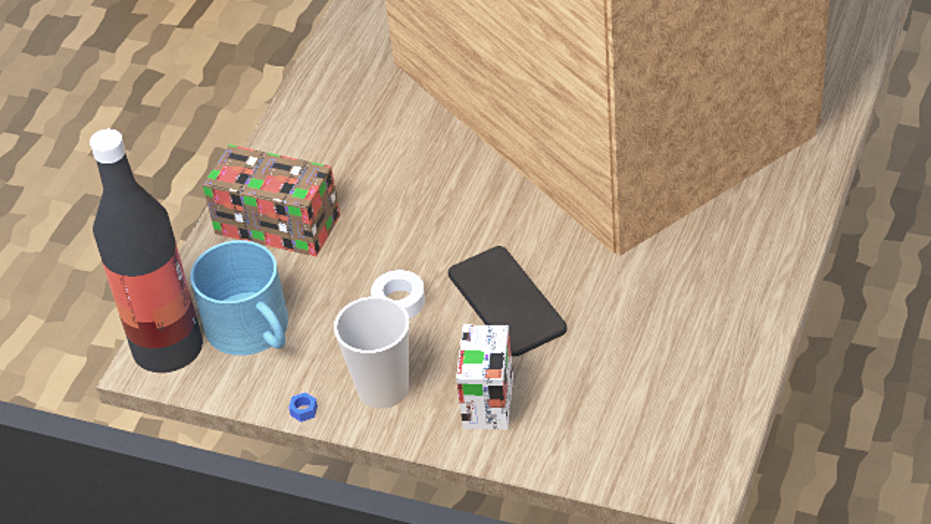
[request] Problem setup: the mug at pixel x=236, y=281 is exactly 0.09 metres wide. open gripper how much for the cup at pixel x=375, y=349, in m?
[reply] 0.07 metres wide.
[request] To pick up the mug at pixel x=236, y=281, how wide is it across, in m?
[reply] I'll go with the given 0.09 metres.
